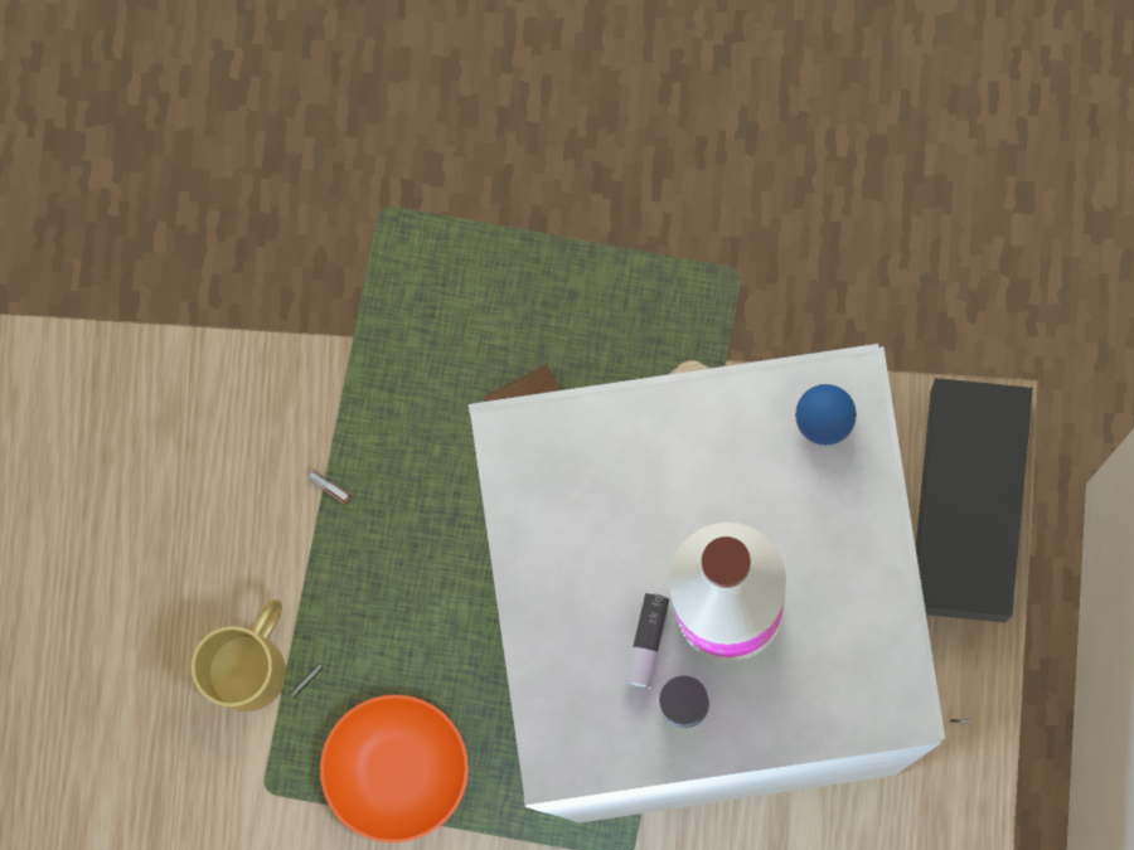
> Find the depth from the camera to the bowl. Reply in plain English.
It's 2.58m away.
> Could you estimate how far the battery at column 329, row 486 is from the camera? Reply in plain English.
The camera is 2.61m from the battery at column 329, row 486.
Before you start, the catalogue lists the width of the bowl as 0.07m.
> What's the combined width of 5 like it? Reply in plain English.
That would be 0.35m.
